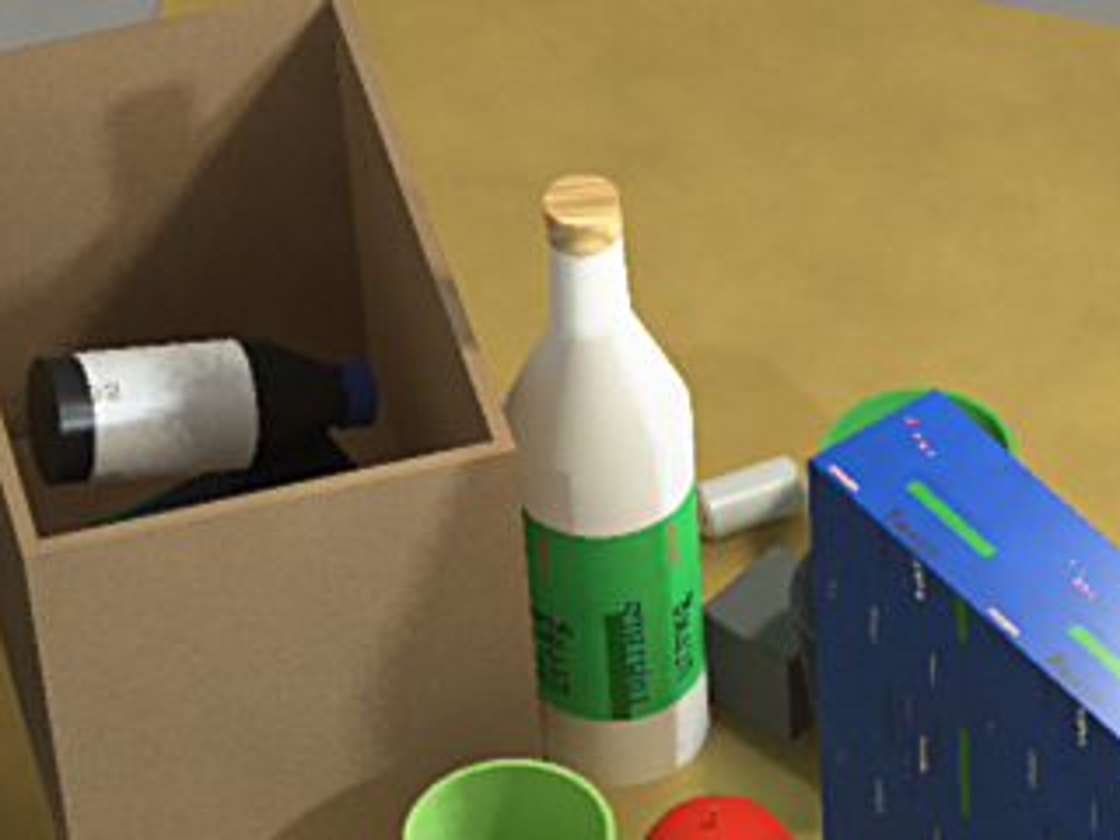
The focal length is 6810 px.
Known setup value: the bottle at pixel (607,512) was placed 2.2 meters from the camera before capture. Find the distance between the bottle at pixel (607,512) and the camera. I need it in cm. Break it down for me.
Depth = 220.0 cm (from the question)
Answer: 220.0 cm
